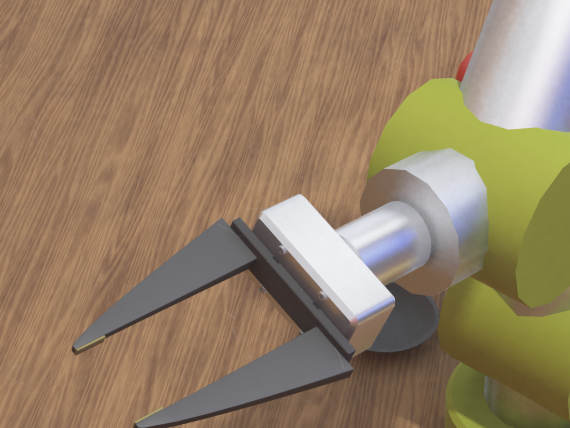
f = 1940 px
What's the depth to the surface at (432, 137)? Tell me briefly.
Approximately 110.6 cm.

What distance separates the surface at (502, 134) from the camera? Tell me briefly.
Somewhere near 109.5 cm.

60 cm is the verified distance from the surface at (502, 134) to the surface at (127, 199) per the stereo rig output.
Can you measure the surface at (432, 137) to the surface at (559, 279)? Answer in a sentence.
I get 11.5 cm.

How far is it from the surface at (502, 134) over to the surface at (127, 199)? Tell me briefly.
Straight line: 60 cm.

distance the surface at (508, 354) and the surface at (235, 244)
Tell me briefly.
33.2 cm

